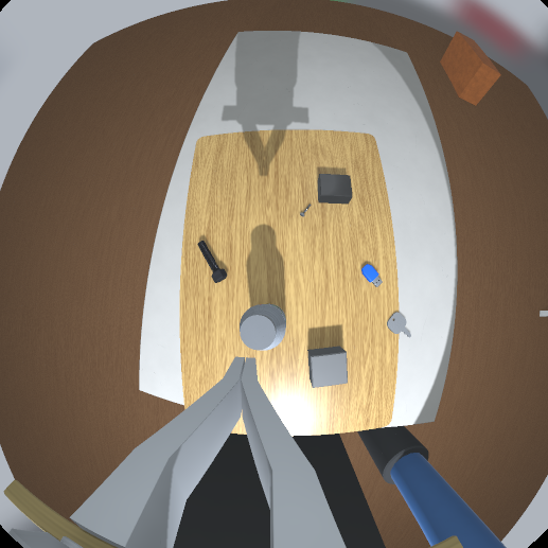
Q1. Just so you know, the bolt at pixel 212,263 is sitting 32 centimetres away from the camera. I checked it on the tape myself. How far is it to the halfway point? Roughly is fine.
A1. 16 centimetres

